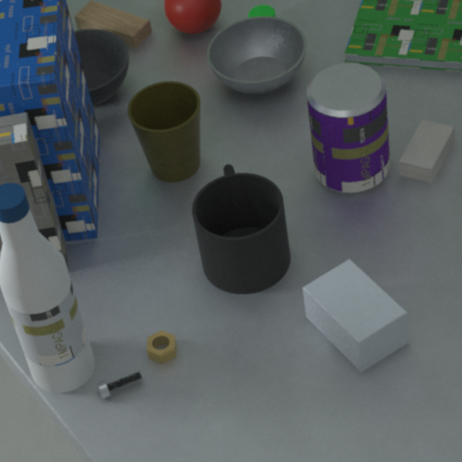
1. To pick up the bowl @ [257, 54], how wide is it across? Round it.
0.1 metres
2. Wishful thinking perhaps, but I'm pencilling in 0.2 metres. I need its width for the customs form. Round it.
0.1 metres
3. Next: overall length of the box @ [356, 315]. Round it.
0.1 metres
